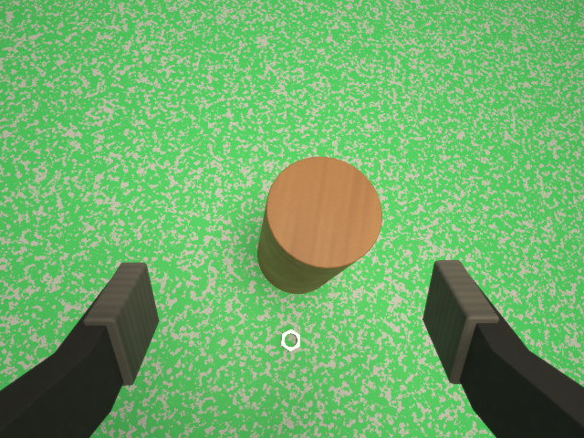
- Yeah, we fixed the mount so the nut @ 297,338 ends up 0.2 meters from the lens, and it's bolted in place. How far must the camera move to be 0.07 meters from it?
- 0.13 meters.
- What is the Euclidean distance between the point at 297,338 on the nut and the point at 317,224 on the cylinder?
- 0.081 meters.
